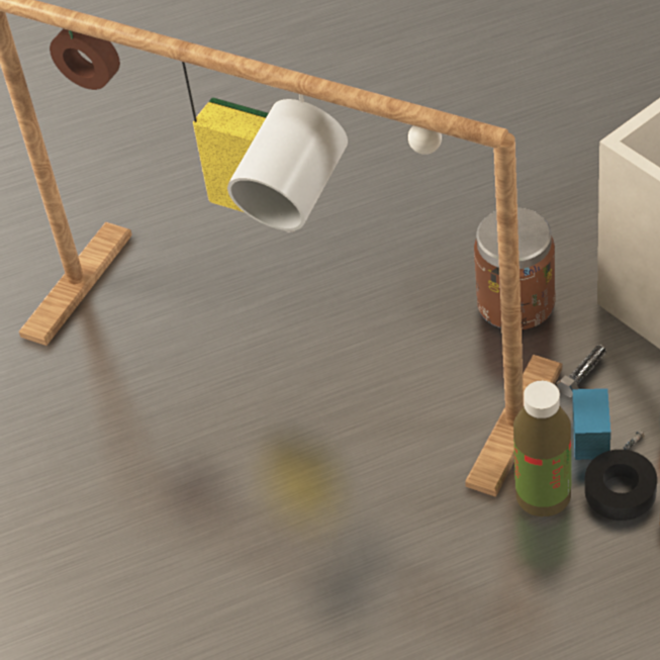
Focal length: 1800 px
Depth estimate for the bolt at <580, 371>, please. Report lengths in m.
1.7 m.
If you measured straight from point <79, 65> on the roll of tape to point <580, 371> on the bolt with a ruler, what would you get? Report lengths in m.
0.54 m.
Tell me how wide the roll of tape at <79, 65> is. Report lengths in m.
0.06 m.
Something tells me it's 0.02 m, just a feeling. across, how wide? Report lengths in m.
0.06 m.
